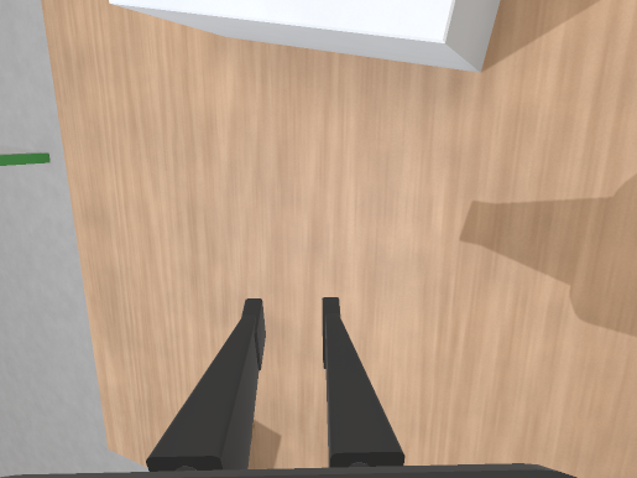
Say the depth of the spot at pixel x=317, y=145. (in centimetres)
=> Estimated at 25.3 centimetres.
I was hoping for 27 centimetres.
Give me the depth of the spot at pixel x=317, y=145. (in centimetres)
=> It's roughly 25.3 centimetres from the lens.
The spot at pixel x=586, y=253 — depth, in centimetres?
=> 20.1 centimetres from the camera.
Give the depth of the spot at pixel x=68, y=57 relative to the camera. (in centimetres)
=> Roughly 33 centimetres from the viewpoint.
